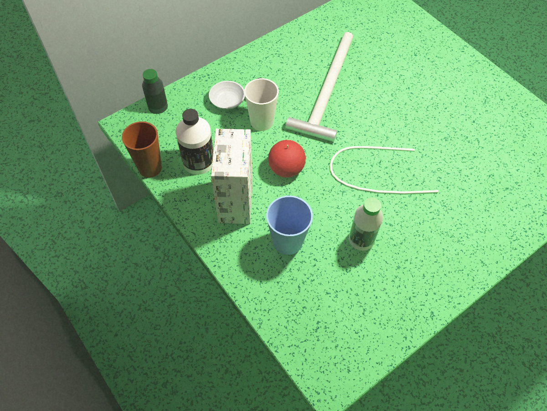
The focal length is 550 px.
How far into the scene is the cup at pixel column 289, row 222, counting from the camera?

42.2 in

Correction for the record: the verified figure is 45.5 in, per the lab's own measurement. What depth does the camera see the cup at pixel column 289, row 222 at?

45.5 in

